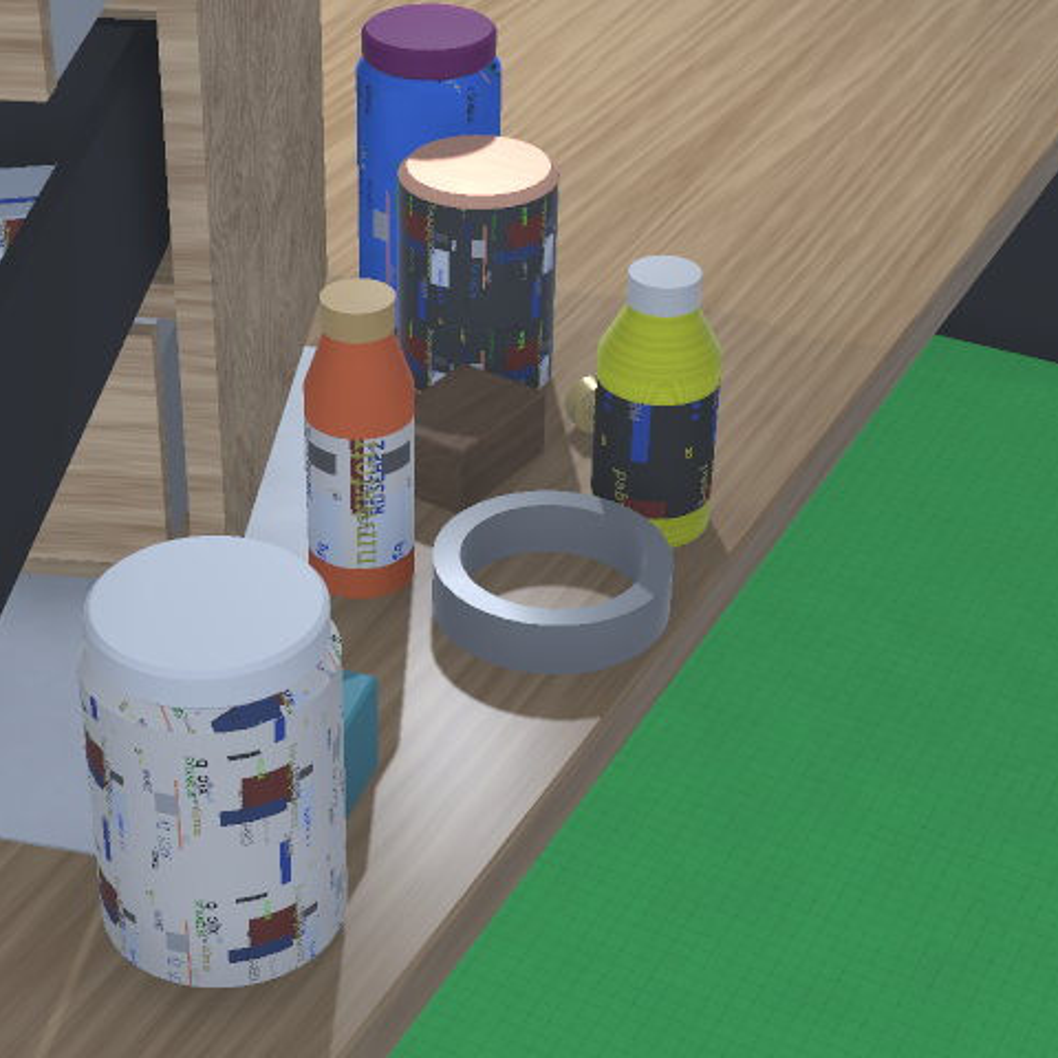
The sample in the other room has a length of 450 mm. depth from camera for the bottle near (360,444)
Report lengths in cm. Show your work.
Real size ≈ 13.5 cm
Opposite edges: (359, 278), (359, 598)
Size in pixels = 598 − 278 = 320 px
Focal length ≈ 2280 px
Distance = focal length × real size ÷ size in pixels = 2280 × 13.5 ÷ 320 = 96.2 cm
